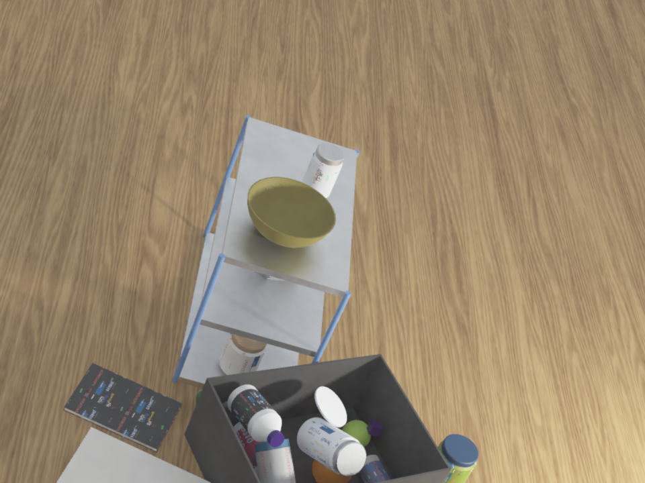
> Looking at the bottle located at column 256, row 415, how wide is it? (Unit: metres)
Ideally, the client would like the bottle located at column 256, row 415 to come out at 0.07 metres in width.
roughly 0.06 metres
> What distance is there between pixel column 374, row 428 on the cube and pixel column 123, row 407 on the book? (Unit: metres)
Approximately 0.51 metres.
